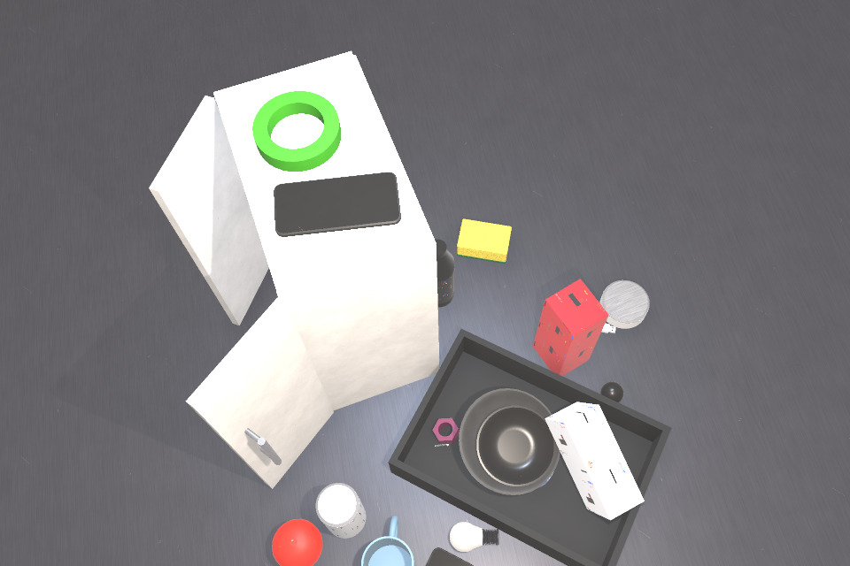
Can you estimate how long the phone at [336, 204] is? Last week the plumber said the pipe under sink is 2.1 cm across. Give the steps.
Depth ≈ 103.1 cm
Opposite edges: (275, 211), (399, 197)
Apparent span = sqrt((399 - 275)^2 + (211 - 197)^2) = 125 px
Focal length ≈ 800 px
Real span = depth * apparent span / focal length = 103.1 * 125 / 800 = 16.1 cm
